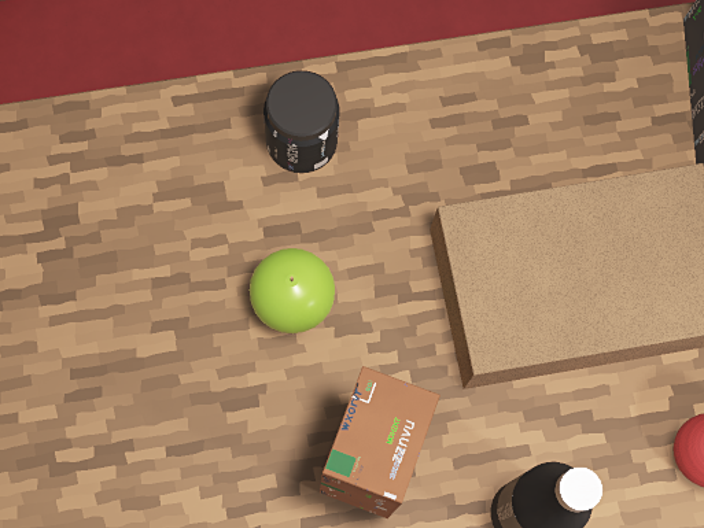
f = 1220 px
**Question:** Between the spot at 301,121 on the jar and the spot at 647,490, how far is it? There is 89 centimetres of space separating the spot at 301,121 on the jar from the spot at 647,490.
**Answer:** 89 centimetres

